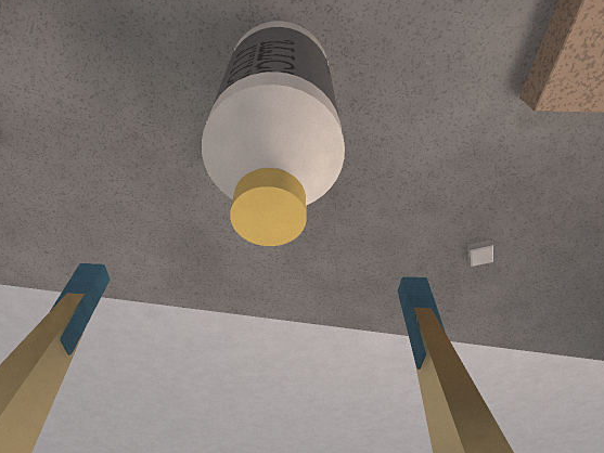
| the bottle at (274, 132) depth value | 16 cm |
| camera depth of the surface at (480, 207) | 36 cm |
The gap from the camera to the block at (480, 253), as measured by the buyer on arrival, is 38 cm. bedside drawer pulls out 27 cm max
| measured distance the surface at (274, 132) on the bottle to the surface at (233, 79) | 5 cm |
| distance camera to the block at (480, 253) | 38 cm |
